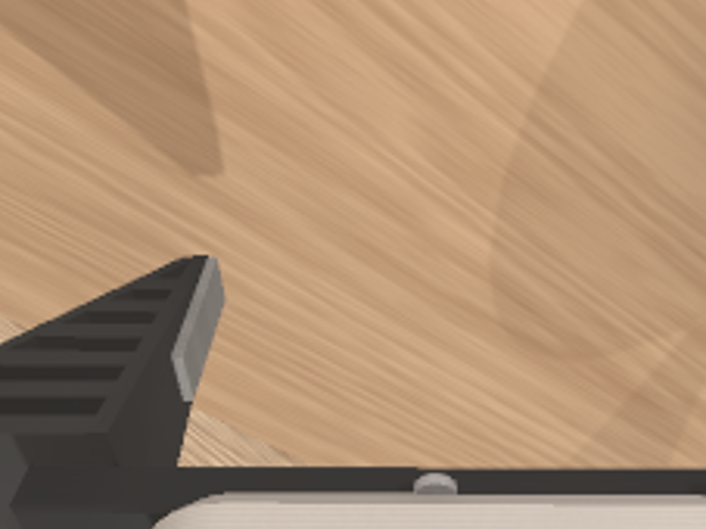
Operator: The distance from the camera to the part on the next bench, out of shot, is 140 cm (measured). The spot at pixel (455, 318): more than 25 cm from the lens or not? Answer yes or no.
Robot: No.
